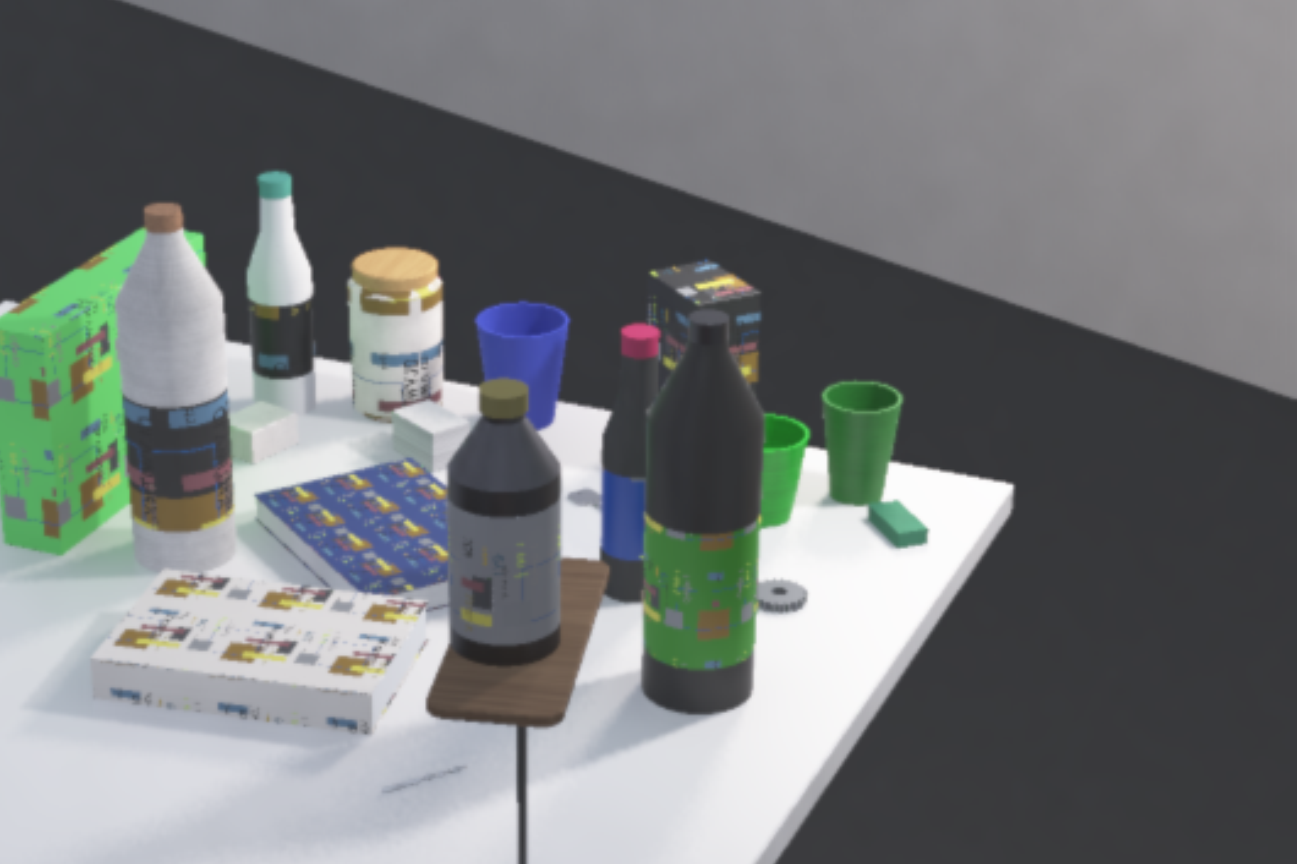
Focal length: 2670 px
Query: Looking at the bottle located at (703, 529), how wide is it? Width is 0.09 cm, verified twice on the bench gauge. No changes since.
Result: 0.09 cm can't be right. It looks like about 0.09m.
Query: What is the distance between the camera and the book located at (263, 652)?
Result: 2.08m
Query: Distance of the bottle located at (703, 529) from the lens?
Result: 1.99m
